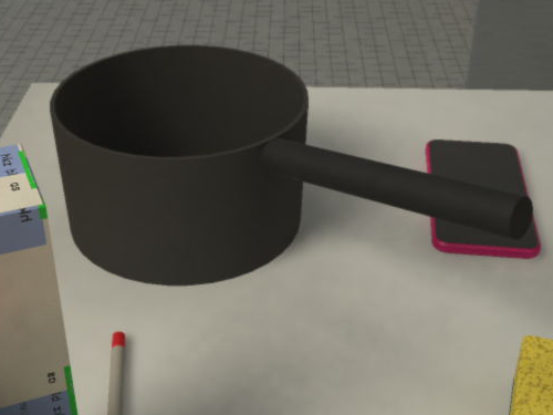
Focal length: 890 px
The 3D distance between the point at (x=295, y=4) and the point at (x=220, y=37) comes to 44.6cm.
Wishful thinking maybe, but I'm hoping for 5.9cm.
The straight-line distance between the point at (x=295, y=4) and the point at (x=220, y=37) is 44.6cm.
